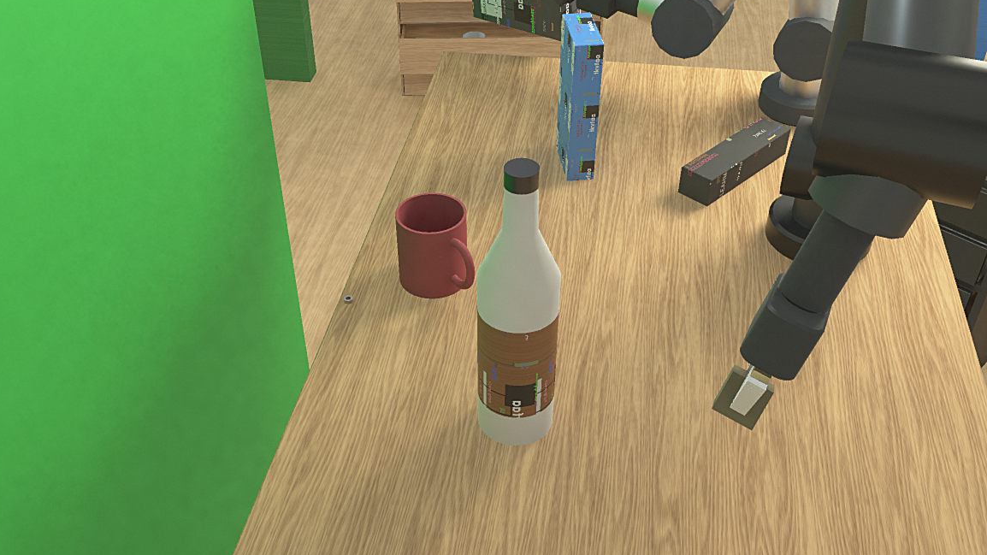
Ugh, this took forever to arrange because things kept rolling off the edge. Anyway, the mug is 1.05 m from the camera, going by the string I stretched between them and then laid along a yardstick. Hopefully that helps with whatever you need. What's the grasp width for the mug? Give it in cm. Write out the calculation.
Distance from the camera ≈ 105.0 cm (from the question)
Opposite edges: (398, 248), (466, 243)
Size in pixels = √((466 − 398)² + (248 − 243)²) = 68 px
Focal length ≈ 1020 px
Real size = distance from the camera × size in pixels / focal length = 105.0 × 68 / 1020 = 7.0 cm
